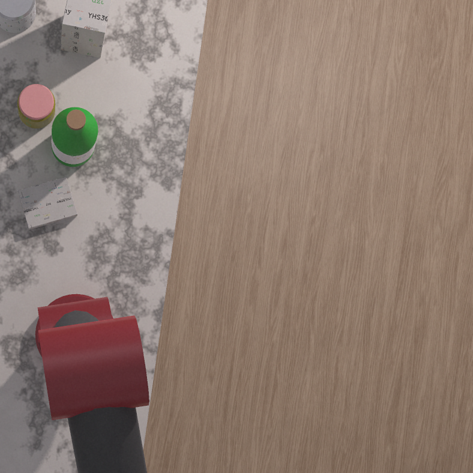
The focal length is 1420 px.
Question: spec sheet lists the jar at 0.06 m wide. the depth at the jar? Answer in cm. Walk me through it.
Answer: Actual size ≈ 6.0 cm (as stated)
Edges: (17, 106), (54, 106)
Size in the image = 54 − 17 = 37 px
Distance = focal length × actual size / size in the image = 1420 × 6.0 / 37 = 230.3 cm
